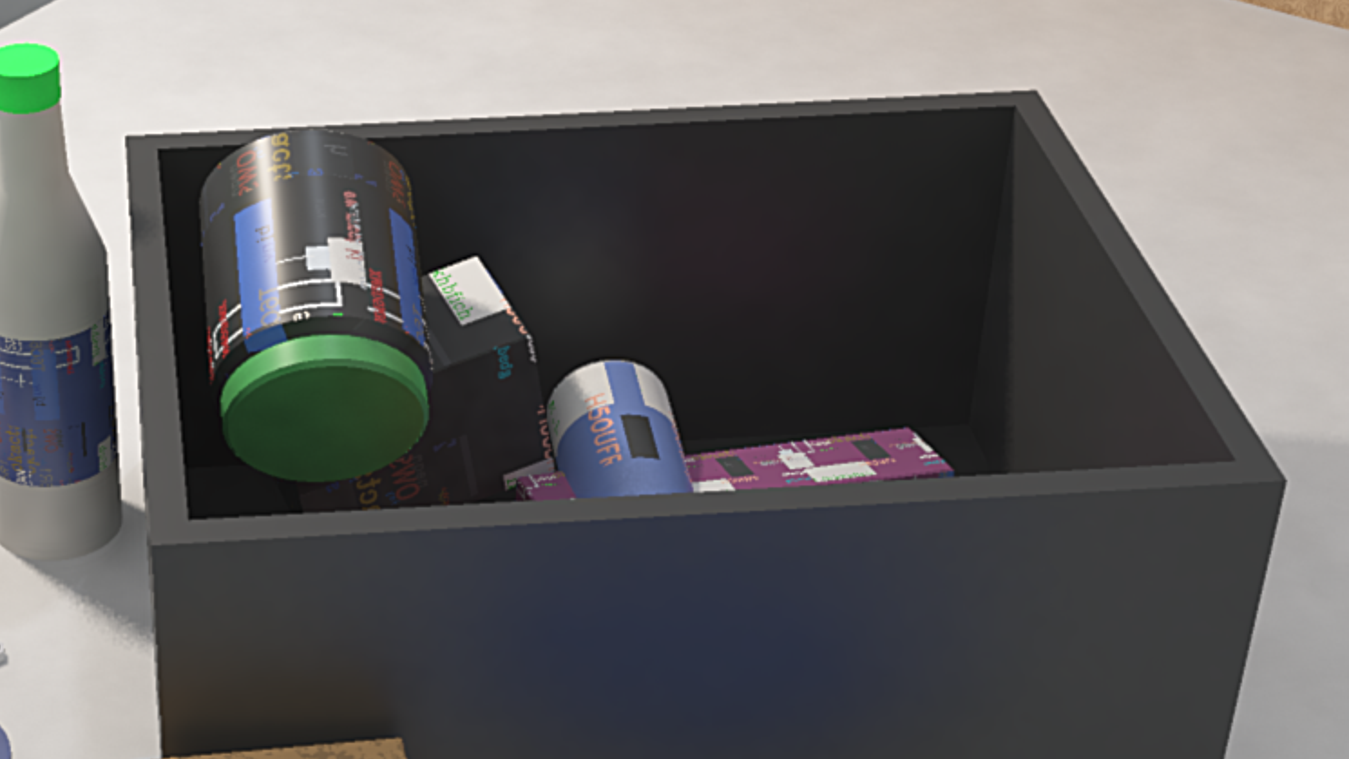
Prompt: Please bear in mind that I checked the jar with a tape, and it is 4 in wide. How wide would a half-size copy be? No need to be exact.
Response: 2 in

